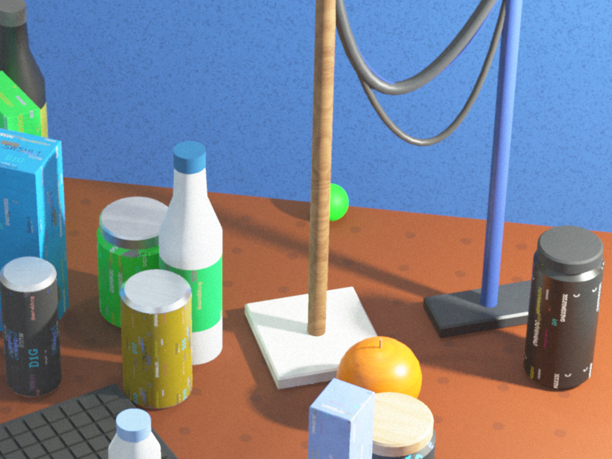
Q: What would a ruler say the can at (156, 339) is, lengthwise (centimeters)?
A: 13
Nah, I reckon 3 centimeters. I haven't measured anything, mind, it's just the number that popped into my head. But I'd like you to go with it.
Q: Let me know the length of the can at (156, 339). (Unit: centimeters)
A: 13
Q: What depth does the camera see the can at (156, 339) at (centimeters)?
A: 222
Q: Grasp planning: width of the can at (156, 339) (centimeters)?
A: 6
